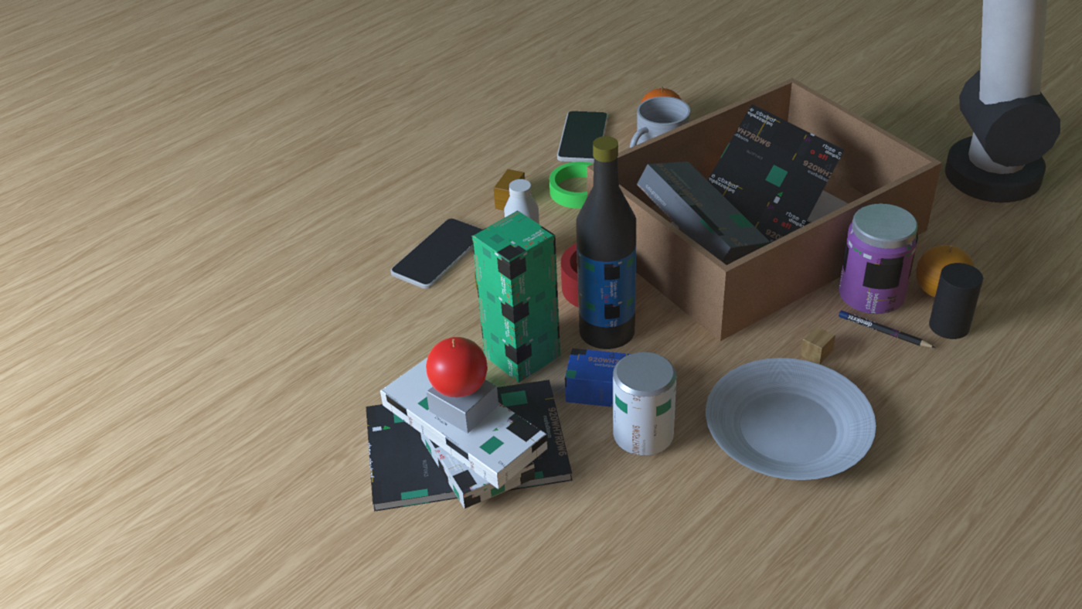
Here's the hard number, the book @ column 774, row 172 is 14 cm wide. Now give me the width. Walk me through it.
Real span ≈ 14.0 cm (as stated)
Answer: 14.0 cm
